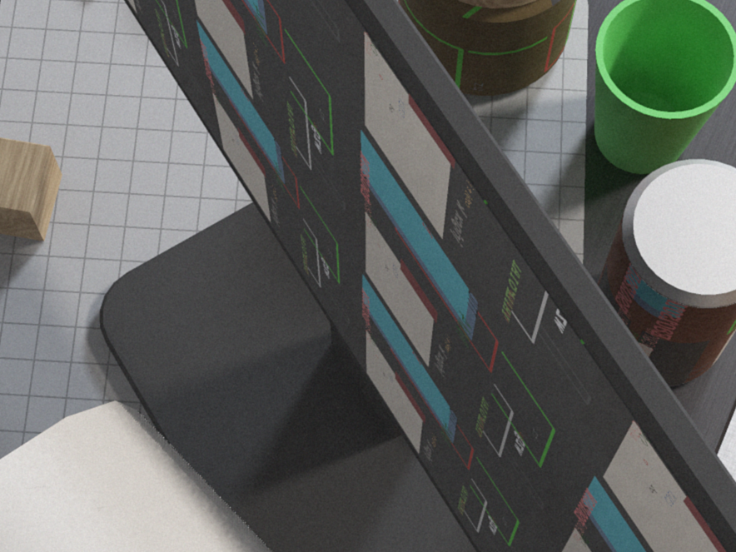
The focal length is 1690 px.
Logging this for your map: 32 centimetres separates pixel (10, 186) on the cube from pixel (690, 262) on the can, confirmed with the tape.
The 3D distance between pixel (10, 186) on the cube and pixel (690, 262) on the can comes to 32 centimetres.
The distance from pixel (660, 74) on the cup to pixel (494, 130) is 9 centimetres.
